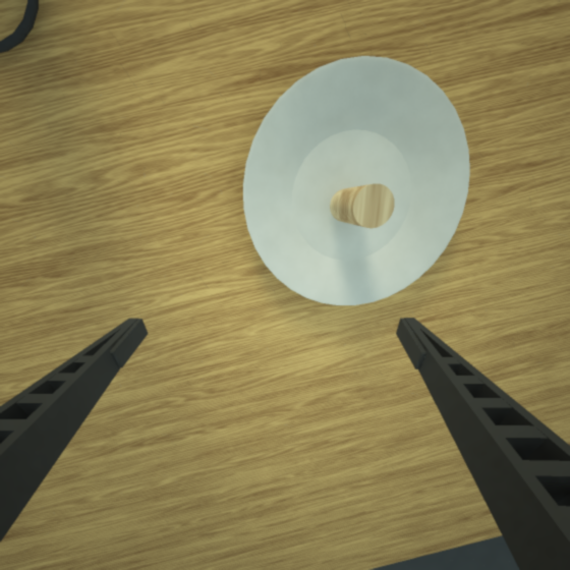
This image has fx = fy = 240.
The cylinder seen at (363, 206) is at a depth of 7 inches.
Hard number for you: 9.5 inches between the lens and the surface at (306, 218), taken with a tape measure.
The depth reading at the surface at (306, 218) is 9.5 inches.
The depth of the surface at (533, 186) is 10.1 inches.
